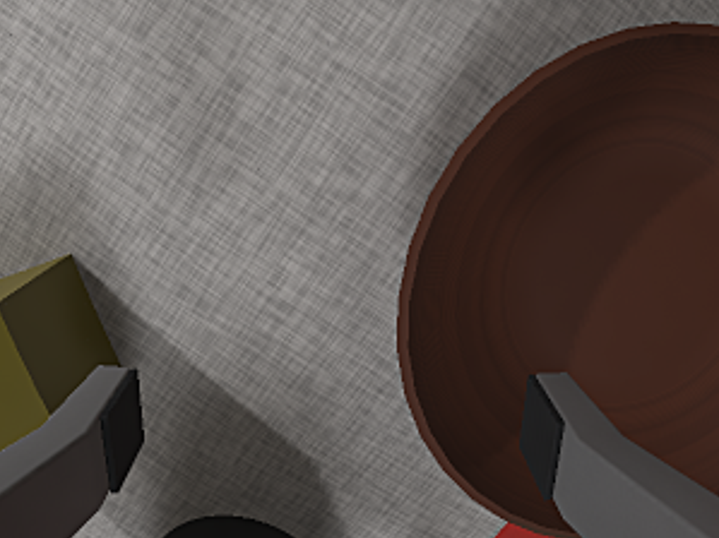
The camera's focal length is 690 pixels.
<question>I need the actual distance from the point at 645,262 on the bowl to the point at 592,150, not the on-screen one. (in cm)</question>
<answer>4.2 cm</answer>
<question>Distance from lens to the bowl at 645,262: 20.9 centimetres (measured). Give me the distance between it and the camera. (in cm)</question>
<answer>20.9 cm</answer>
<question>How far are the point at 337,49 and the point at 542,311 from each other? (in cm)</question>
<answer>10.2 cm</answer>
